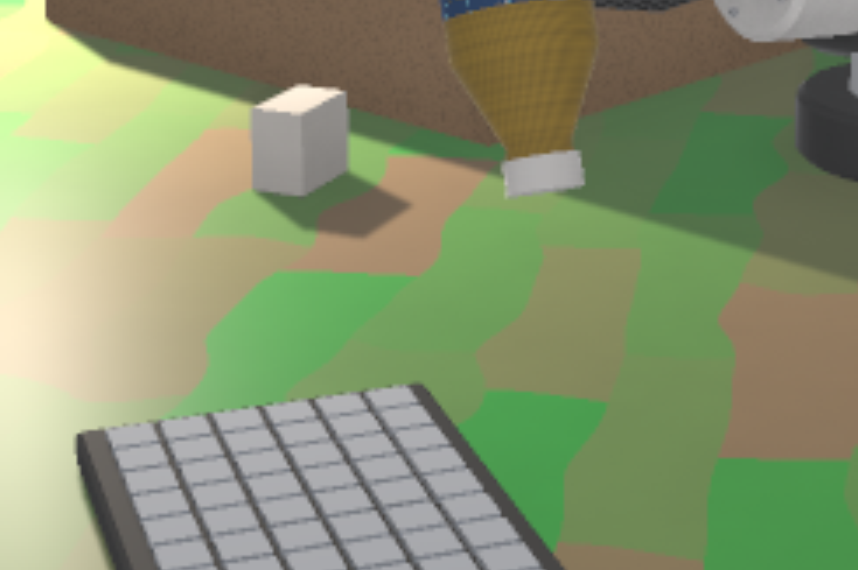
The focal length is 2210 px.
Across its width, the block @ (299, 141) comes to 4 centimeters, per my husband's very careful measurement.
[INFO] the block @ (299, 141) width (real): 4 centimeters
